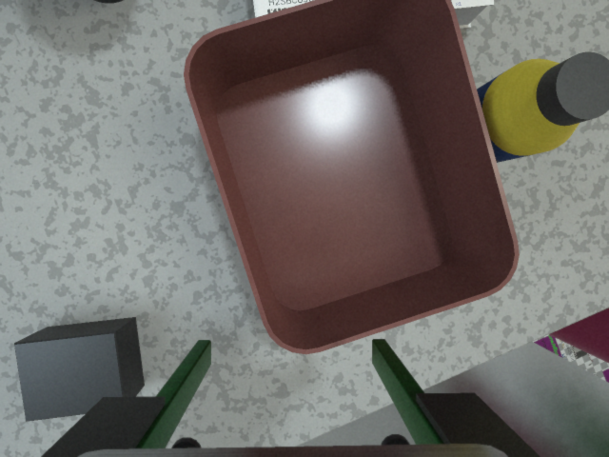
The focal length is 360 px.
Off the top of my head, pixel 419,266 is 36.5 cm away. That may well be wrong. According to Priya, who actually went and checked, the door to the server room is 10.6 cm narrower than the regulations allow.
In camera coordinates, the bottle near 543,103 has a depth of 17.2 cm.
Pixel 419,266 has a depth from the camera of 27.1 cm.
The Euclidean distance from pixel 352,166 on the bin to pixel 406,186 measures 4.3 cm.
